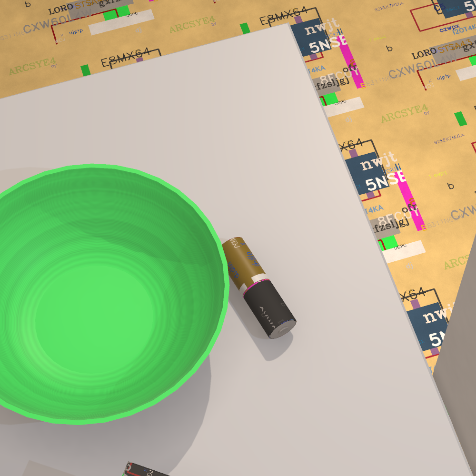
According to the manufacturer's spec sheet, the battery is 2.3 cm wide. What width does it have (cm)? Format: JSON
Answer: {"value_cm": 2.3}
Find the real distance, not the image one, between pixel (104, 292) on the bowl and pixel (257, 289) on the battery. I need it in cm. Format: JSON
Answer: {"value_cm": 11.6}
